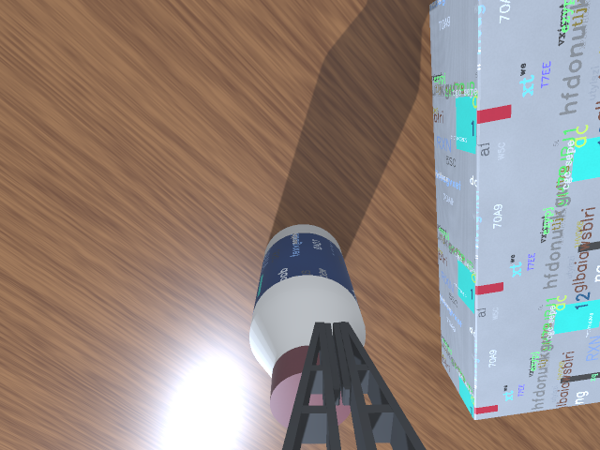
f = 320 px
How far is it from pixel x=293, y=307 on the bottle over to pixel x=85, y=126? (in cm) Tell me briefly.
About 16.2 centimetres apart.
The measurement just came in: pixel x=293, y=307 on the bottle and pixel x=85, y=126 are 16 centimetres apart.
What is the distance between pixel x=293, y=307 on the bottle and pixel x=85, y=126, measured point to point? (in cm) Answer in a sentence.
The stated value is 16 centimetres.
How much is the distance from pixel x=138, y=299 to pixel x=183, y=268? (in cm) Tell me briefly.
Straight line: 4.2 centimetres.
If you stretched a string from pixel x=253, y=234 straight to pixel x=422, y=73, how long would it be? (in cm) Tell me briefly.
Straight line: 13.7 centimetres.
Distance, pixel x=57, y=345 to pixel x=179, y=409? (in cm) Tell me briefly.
Straight line: 10.4 centimetres.
